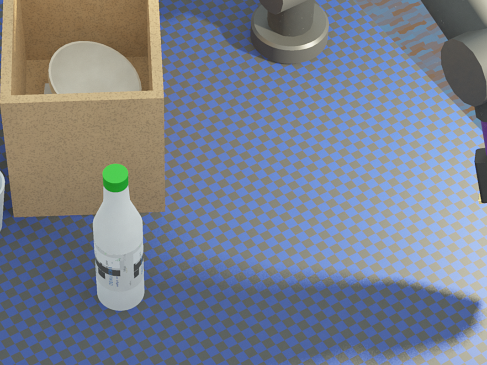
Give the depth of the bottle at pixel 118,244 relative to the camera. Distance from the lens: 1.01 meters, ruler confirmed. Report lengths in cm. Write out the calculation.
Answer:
Depth ≈ 101.0 cm (as stated)
Answer: 101.0 cm
